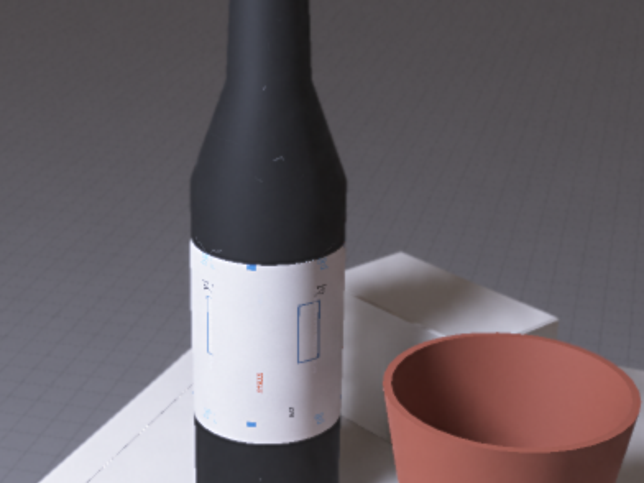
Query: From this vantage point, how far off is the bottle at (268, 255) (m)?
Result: 0.51 m
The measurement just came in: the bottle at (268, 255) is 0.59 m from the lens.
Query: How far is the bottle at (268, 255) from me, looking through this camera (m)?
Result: 0.59 m
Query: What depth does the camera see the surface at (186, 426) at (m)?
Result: 0.73 m
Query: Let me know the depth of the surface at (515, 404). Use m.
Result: 0.64 m
